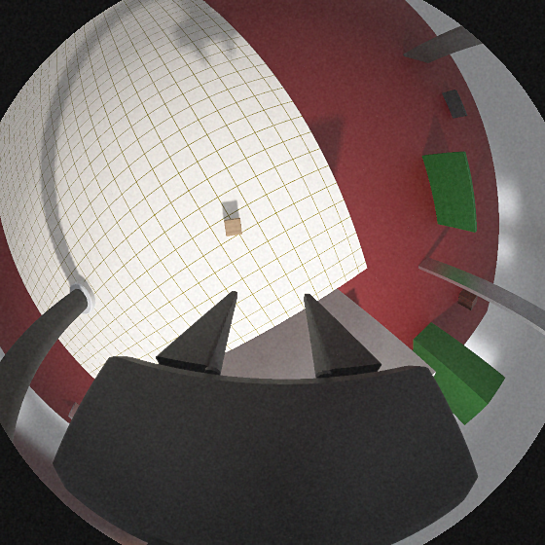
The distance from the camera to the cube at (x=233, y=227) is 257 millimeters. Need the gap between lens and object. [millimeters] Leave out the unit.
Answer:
257
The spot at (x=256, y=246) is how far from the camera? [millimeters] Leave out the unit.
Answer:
296
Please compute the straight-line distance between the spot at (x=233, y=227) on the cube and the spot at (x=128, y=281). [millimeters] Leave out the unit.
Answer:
205
